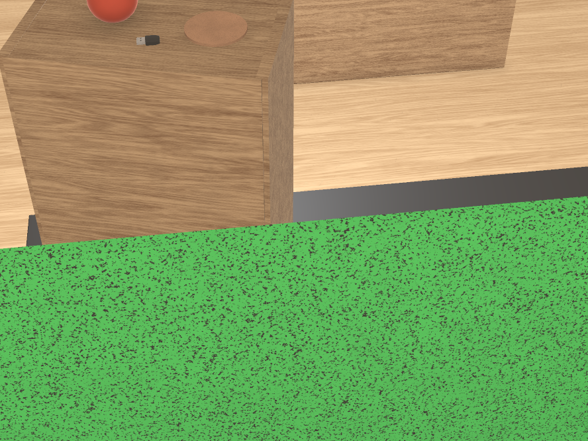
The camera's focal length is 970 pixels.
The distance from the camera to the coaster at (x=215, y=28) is 134.7 centimeters.
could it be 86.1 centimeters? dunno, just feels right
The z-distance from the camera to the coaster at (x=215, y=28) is 134.7 centimeters.
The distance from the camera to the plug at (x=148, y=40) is 131.8 centimeters.
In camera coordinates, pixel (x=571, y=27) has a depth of 376.5 centimeters.
